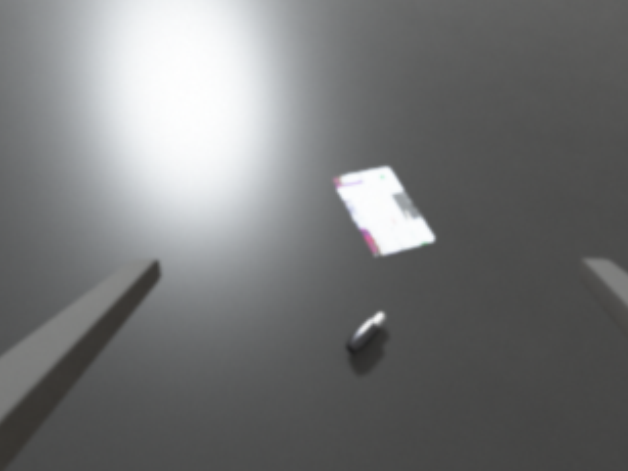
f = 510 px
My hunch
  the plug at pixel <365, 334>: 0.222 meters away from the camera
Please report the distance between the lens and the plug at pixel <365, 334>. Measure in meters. Approximately 0.328 meters.
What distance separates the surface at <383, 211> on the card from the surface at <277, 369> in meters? Approximately 0.158 meters.
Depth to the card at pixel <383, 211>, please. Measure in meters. Approximately 0.412 meters.
